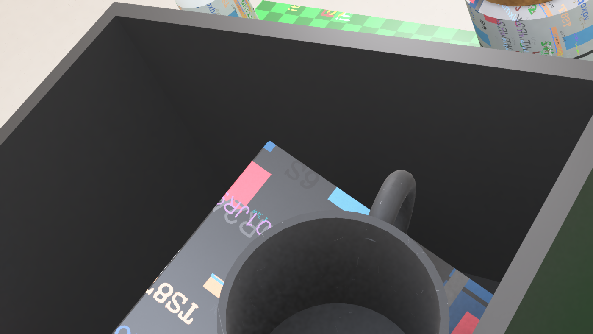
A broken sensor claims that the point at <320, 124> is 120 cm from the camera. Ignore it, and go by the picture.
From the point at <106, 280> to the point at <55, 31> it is 191 cm.
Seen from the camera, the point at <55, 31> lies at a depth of 243 cm.
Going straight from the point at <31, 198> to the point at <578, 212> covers 29 cm.
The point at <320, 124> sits 54 cm from the camera.
